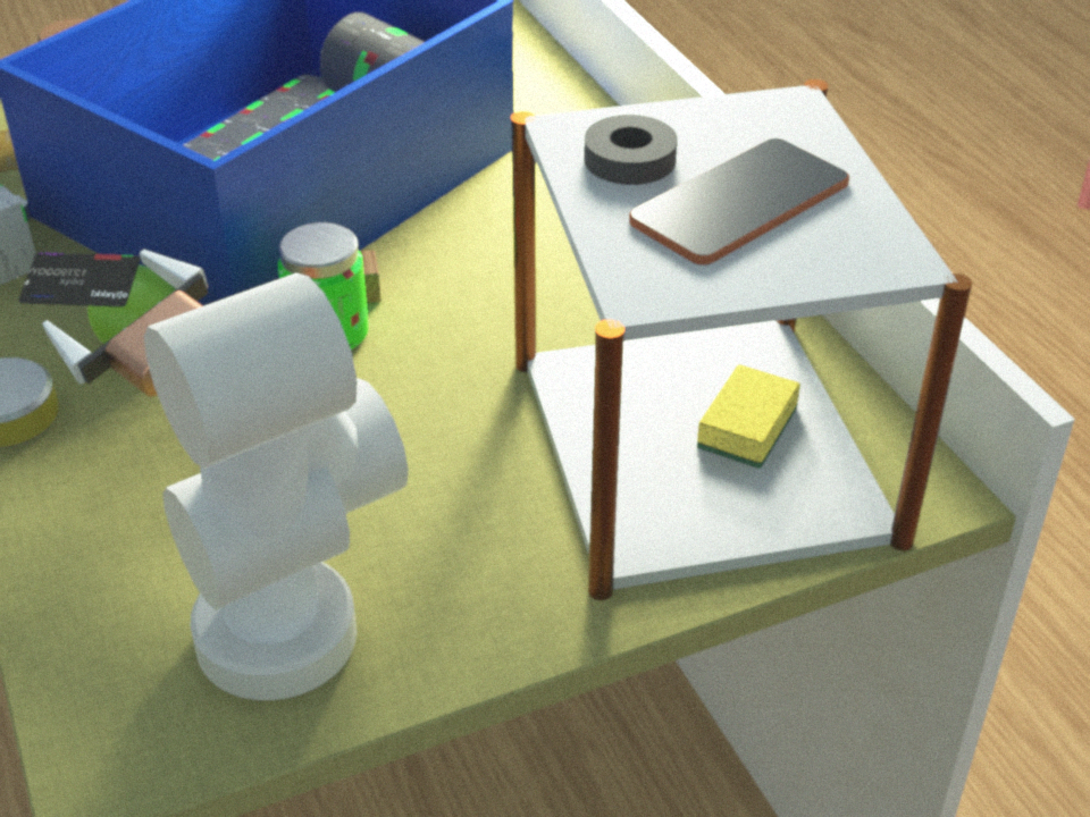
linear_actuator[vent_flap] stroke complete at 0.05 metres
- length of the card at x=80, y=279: 0.08 metres.
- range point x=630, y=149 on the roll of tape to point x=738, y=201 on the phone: 0.09 metres.
